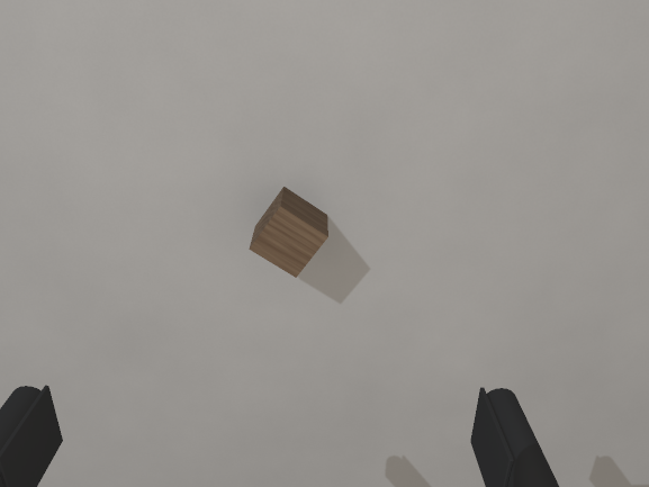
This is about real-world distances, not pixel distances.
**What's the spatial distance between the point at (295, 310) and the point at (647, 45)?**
17.3 centimetres

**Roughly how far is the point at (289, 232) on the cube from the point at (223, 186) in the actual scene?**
3.7 centimetres

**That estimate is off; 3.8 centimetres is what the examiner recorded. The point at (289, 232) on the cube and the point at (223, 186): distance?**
3.8 centimetres

